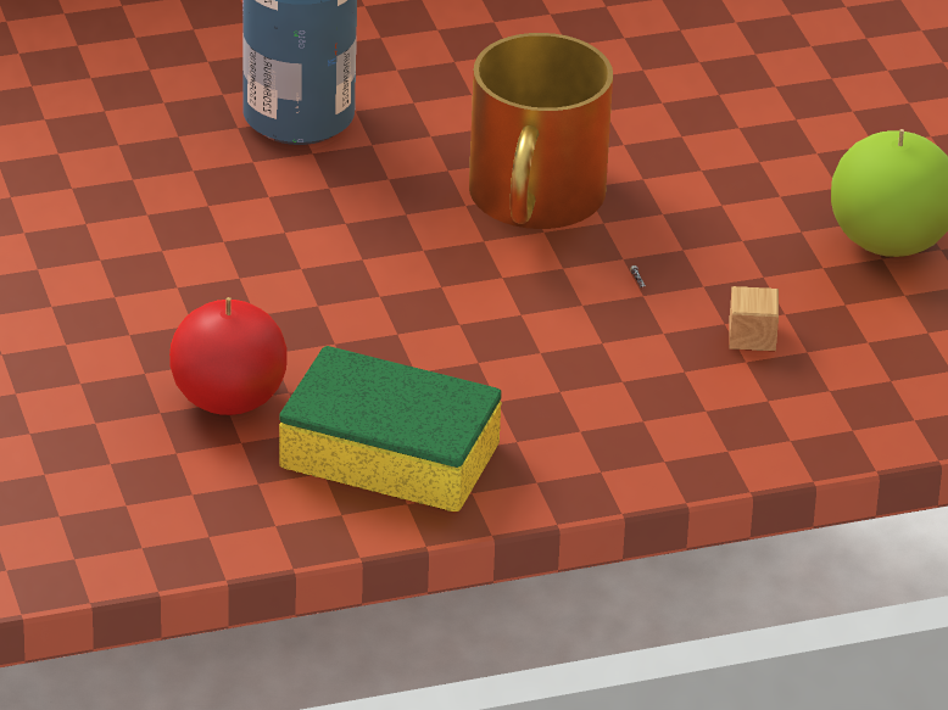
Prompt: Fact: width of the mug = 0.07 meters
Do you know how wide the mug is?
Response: 0.07 meters

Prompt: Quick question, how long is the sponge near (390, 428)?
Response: 0.1 meters

